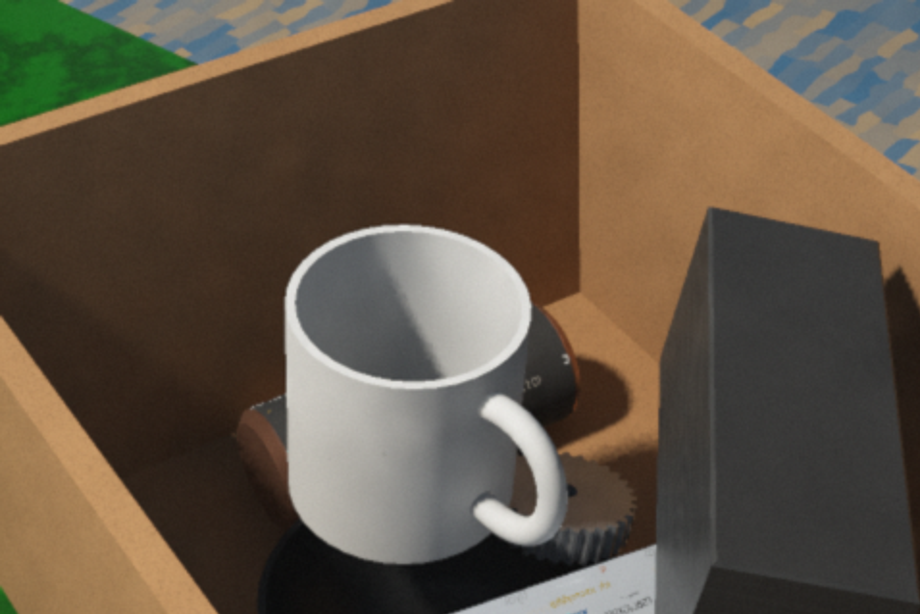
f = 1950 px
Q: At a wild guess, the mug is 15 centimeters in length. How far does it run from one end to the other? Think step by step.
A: Distance ≈ 67.5 cm
Endpoints: (388, 225), (438, 559)
Apparent size = √((438 − 388)² + (559 − 225)²) = 338 px
True size = distance × apparent size ÷ focal length = 67.5 × 338 ÷ 1950 = 11.7 cm
